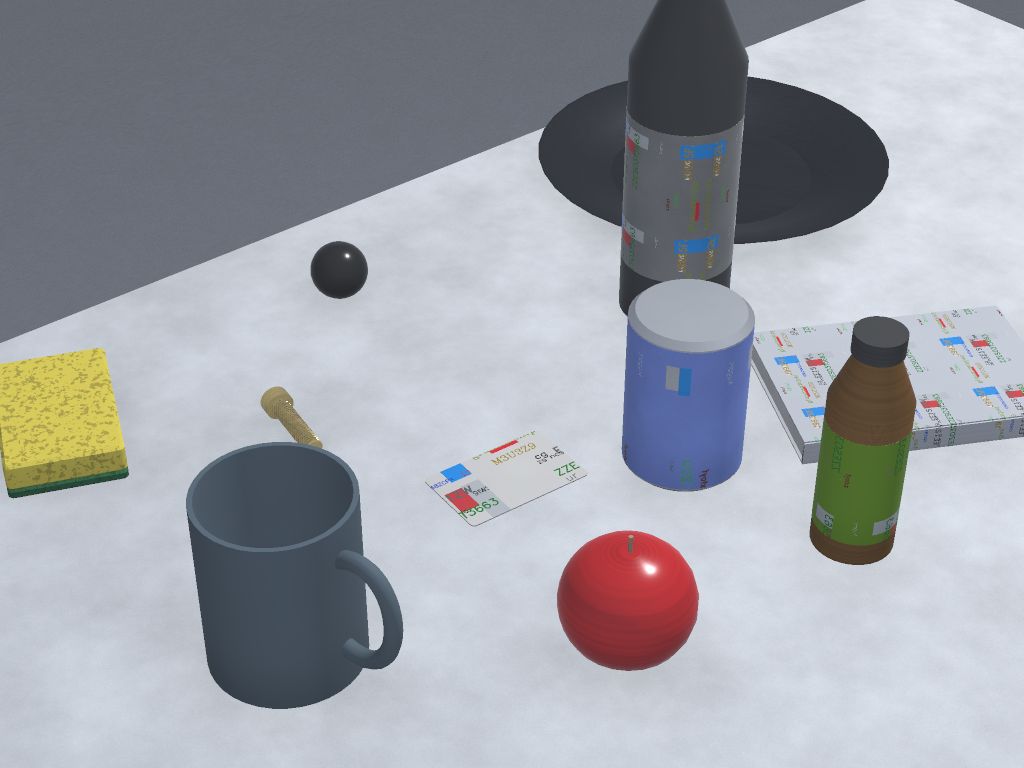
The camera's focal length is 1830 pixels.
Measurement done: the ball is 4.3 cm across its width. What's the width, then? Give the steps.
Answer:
True size ≈ 4.3 cm (your figure)
Answer: 4.3 cm
